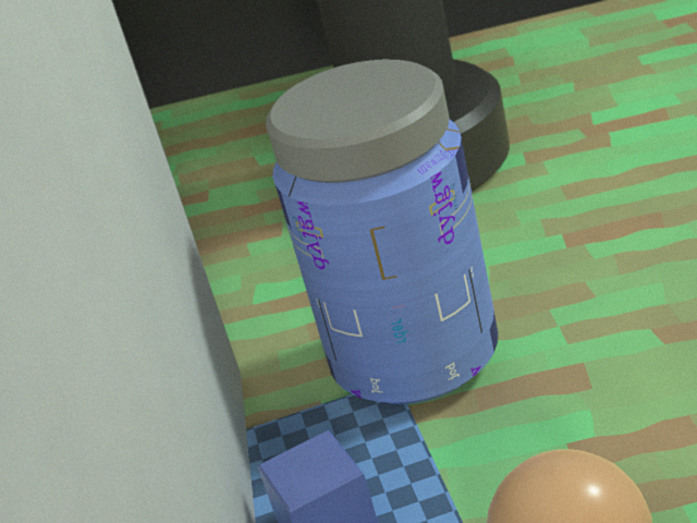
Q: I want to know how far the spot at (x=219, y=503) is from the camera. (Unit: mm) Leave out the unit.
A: 306
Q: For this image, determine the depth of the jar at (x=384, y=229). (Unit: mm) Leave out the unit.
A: 351
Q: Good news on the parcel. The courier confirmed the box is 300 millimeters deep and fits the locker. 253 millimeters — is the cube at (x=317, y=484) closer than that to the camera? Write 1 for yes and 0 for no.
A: 0
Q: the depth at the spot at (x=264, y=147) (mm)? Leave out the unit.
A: 587
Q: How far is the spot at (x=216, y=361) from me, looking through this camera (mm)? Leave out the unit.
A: 373
